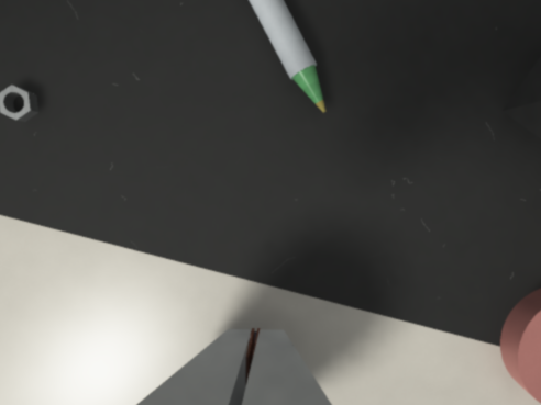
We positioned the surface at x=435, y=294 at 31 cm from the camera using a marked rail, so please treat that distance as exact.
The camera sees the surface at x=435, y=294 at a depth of 31 cm.
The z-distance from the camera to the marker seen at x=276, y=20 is 27.8 cm.
